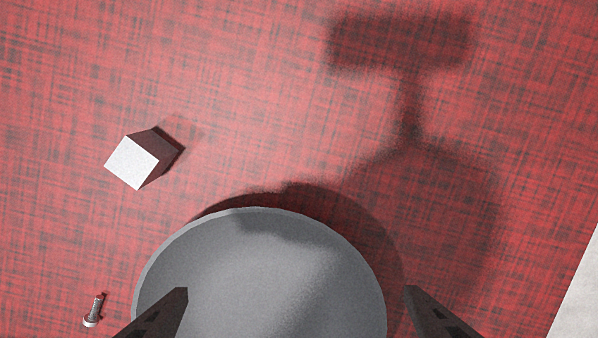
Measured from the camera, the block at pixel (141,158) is 192 millimetres away.
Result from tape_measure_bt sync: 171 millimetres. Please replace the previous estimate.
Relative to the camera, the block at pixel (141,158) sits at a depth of 171 millimetres.
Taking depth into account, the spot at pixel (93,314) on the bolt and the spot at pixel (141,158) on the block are 106 millimetres apart.
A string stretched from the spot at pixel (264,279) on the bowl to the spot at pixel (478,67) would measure 157 millimetres.
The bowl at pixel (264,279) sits 209 millimetres from the camera.
